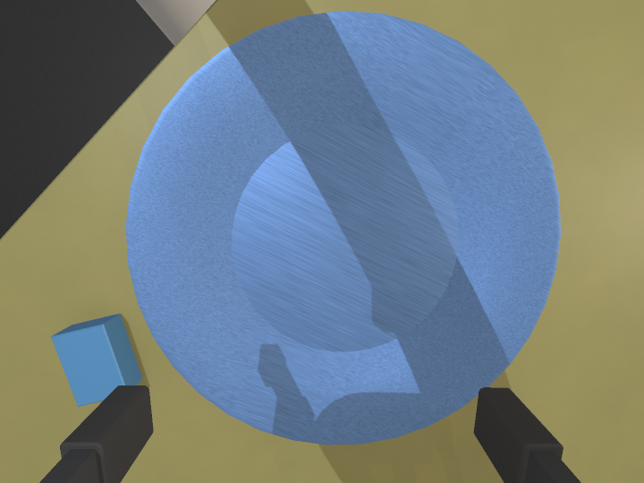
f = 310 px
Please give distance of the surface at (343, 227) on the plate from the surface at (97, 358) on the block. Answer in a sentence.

A string stretched from the surface at (343, 227) on the plate to the surface at (97, 358) on the block would measure 6.9 in.

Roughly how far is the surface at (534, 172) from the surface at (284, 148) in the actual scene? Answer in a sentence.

The segment joining the surface at (534, 172) and the surface at (284, 148) has a length of 6.1 in.

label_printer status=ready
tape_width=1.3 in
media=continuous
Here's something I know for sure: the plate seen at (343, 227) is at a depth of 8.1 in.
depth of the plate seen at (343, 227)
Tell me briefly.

The plate seen at (343, 227) sits 8.1 in from the camera.

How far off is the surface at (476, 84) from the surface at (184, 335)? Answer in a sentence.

Taking depth into account, the surface at (184, 335) and the surface at (476, 84) are 9.1 in apart.

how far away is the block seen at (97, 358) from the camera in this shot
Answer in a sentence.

In camera coordinates, the block seen at (97, 358) has a depth of 7.6 in.

